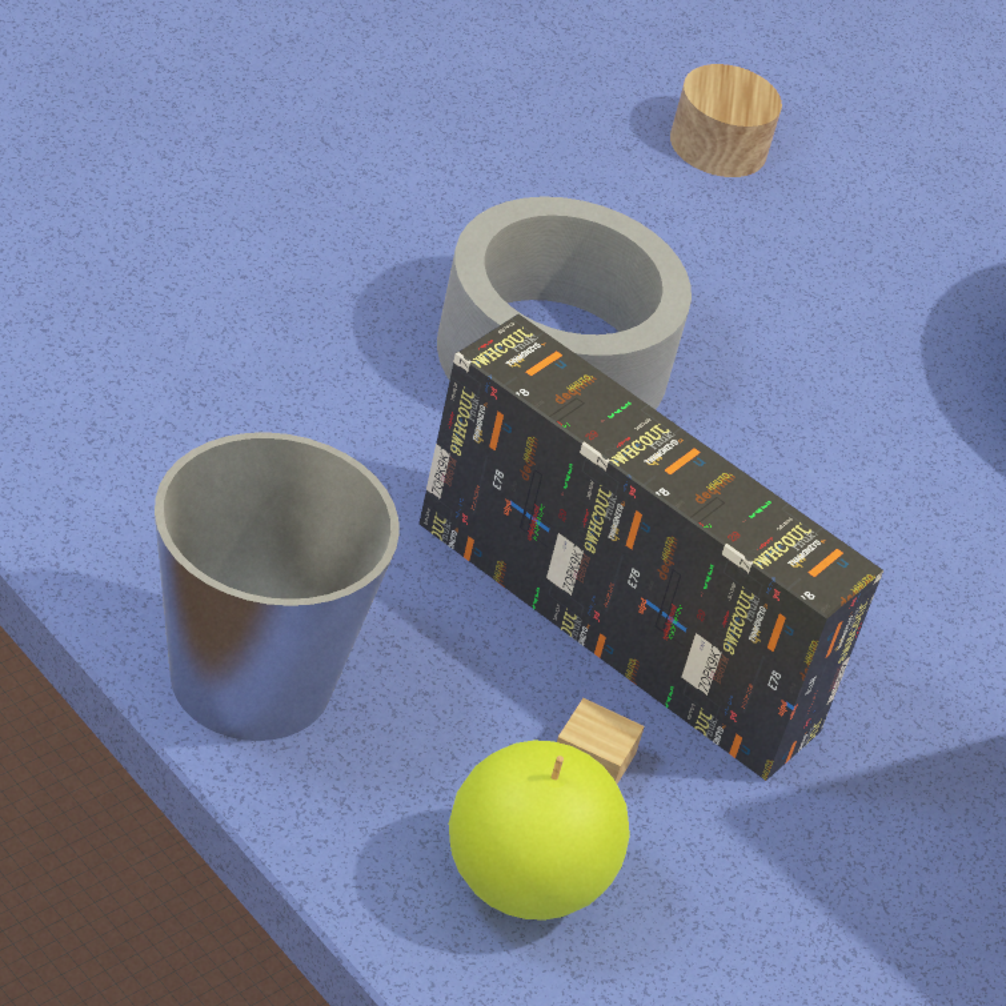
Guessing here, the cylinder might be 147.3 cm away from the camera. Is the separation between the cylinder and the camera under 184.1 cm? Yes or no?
Yes.
